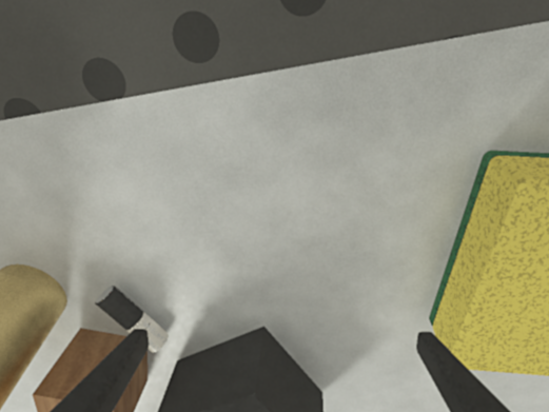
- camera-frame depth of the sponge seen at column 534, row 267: 143 millimeters
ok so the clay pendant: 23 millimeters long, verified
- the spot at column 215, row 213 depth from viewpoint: 184 millimeters
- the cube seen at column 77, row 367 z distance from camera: 217 millimeters
